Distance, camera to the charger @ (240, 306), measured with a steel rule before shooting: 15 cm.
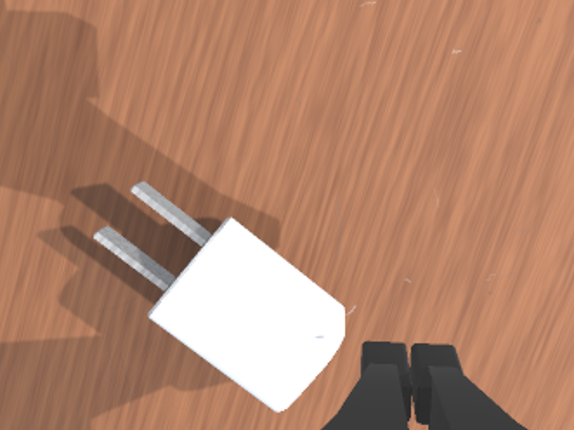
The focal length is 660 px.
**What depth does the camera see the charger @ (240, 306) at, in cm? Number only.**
15

